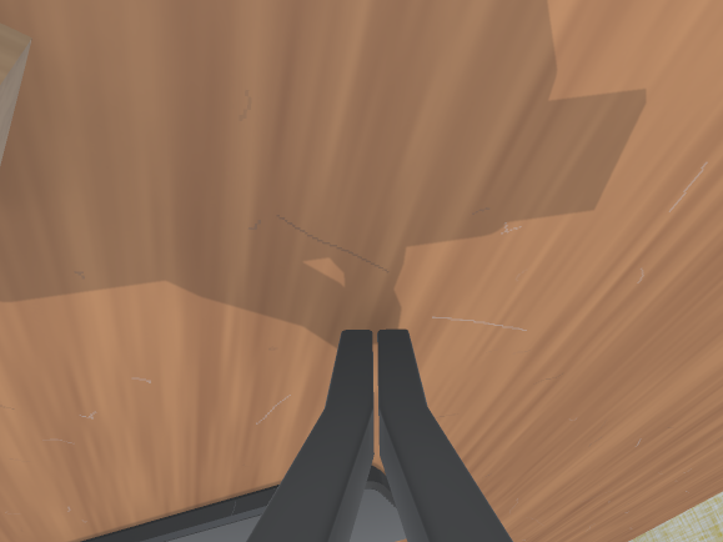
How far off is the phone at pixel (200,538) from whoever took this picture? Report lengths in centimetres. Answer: roughly 17.9cm
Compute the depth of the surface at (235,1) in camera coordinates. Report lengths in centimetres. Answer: roughly 6.3cm
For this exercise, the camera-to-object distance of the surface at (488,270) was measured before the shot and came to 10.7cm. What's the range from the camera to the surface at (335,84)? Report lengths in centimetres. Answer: roughly 7.3cm
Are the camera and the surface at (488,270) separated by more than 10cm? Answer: yes
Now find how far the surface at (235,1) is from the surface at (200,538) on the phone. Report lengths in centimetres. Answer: roughly 17.6cm
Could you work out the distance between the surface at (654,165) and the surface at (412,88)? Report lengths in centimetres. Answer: roughly 5cm
